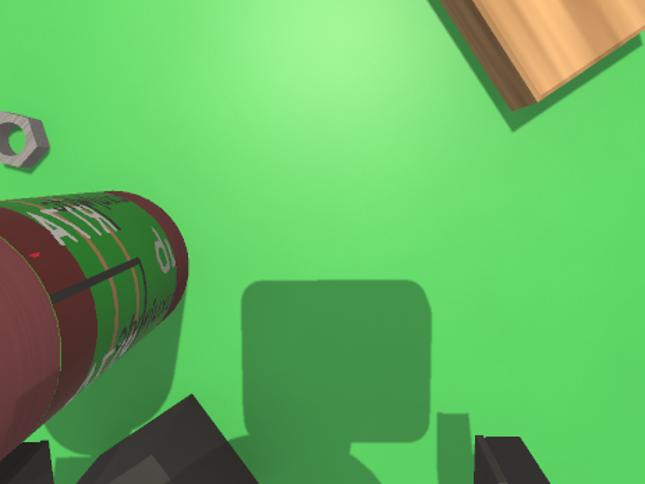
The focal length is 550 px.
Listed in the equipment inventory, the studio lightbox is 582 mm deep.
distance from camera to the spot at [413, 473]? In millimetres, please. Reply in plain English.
The depth of the spot at [413, 473] is 193 mm.
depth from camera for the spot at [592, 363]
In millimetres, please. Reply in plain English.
The z-distance from the camera to the spot at [592, 363] is 186 mm.
